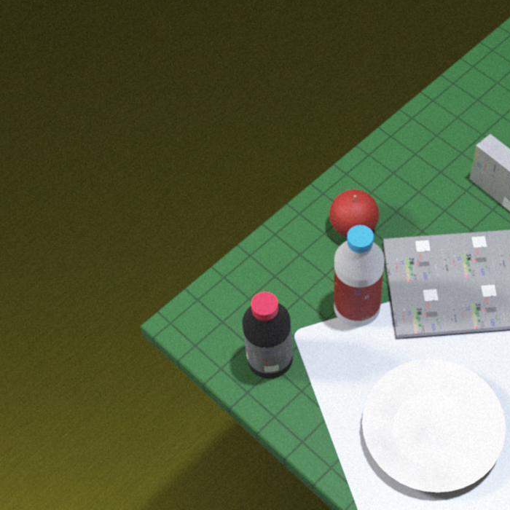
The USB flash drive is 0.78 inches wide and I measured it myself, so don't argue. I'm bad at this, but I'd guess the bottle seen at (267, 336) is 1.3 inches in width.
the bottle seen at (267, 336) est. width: 2.1 inches
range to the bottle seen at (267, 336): 46.5 inches
